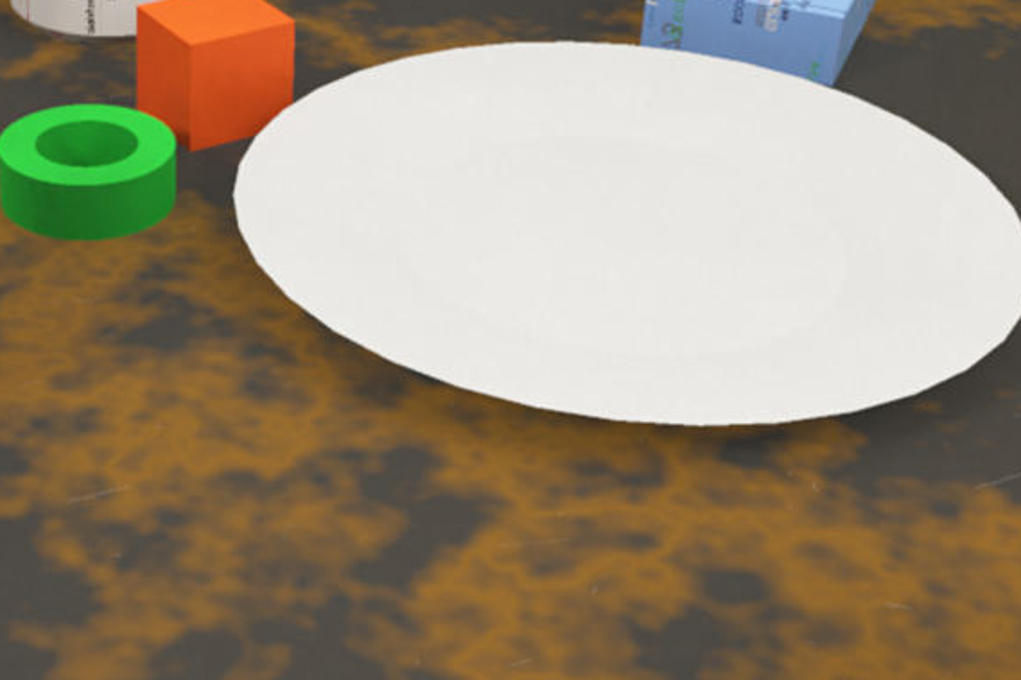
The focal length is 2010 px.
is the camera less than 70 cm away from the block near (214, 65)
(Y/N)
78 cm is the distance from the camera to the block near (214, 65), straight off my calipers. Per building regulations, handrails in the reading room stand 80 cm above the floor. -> N.
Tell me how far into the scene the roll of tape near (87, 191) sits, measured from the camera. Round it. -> Approx. 72 cm.
